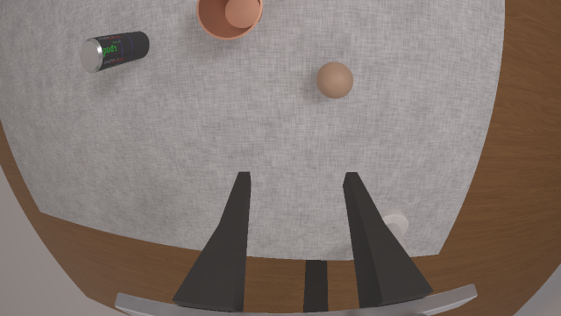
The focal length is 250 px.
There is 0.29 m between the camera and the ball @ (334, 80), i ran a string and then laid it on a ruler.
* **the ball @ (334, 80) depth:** 0.29 m
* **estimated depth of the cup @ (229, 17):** 0.304 m
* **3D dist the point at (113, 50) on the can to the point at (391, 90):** 0.389 m
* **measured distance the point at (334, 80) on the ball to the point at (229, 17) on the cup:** 0.171 m
